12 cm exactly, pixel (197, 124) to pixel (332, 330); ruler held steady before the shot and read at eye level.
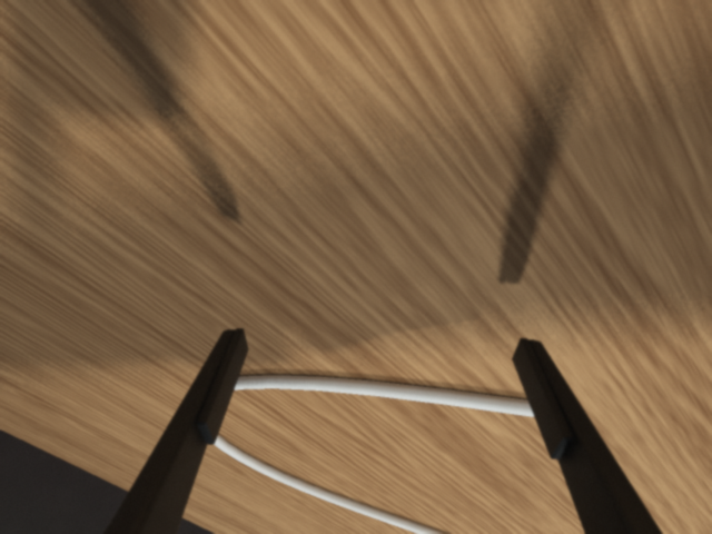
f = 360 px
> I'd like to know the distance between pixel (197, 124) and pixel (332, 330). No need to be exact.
12 cm
